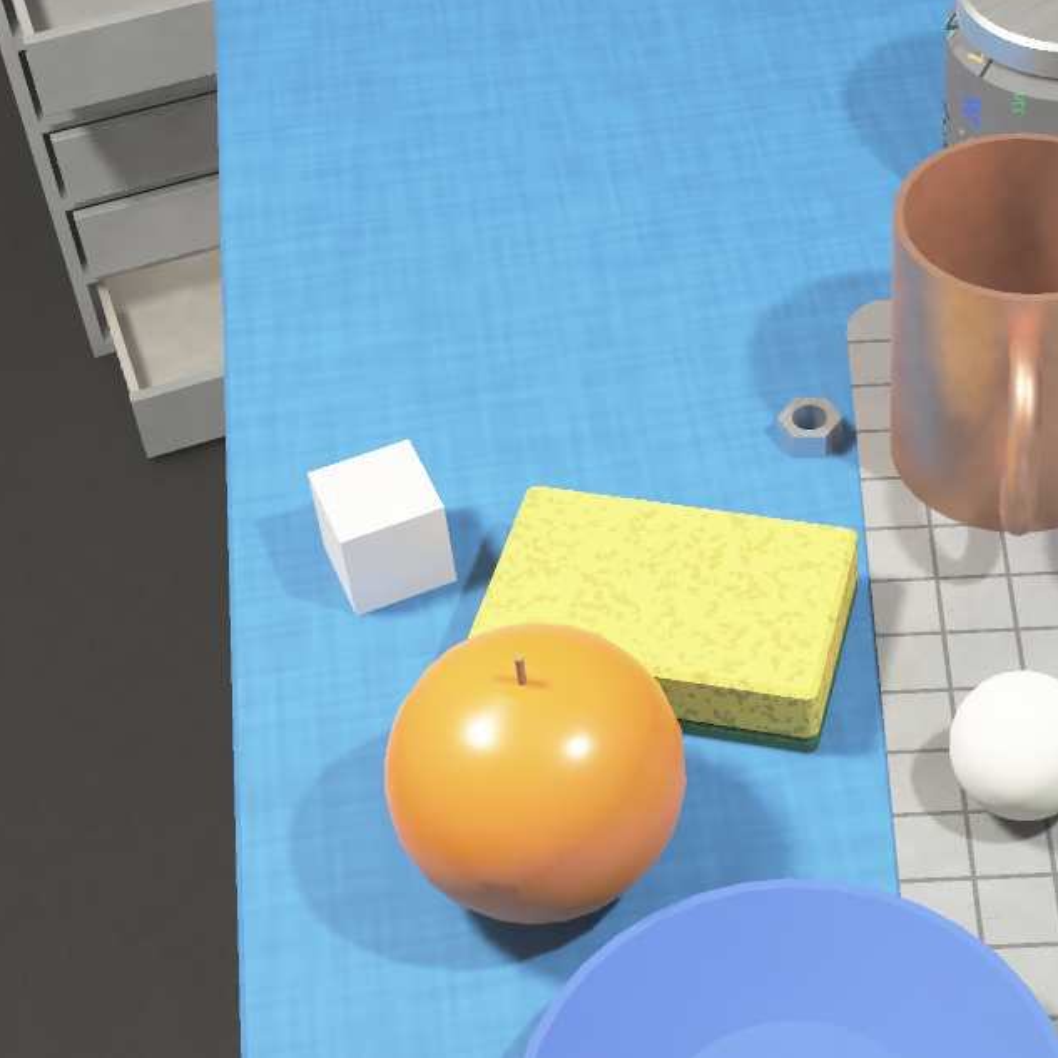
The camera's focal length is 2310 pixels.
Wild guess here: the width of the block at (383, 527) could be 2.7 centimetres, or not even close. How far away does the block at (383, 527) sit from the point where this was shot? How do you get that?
True span ≈ 3.8 cm
Endpoints: (325, 547), (441, 506)
Span in the image = √((441 - 325)² + (547 - 506)²) = 123 px
Distance from the camera = focal length · true span / span in the image = 2310 · 3.8 / 123 = 71.4 cm
